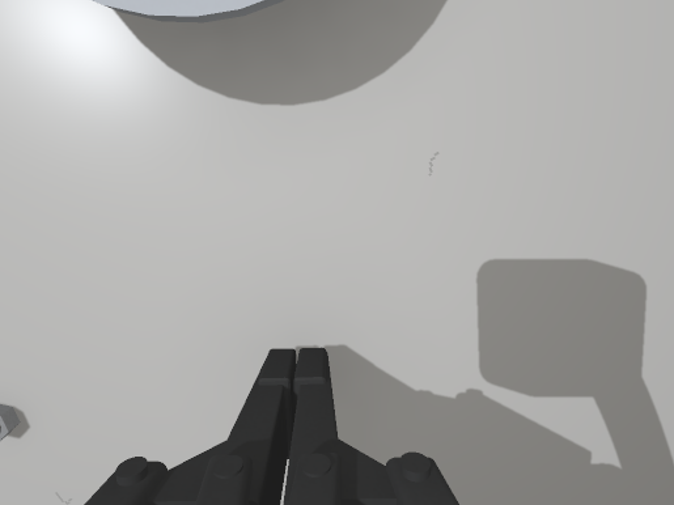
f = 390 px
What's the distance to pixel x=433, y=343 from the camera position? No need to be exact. 12 cm
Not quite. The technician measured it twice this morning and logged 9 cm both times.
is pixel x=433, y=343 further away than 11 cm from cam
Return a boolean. False
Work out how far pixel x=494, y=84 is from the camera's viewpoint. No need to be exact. 8 cm
